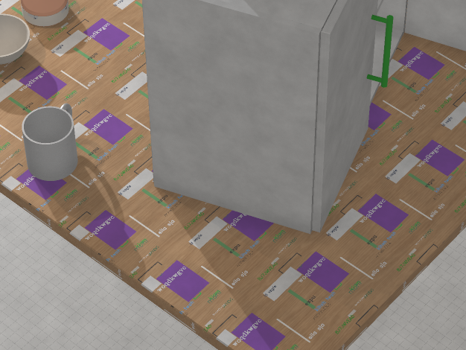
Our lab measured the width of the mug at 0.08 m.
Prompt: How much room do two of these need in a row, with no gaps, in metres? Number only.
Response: 0.16

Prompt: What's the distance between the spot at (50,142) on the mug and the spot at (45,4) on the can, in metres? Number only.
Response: 0.3

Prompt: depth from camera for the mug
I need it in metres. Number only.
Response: 2.76

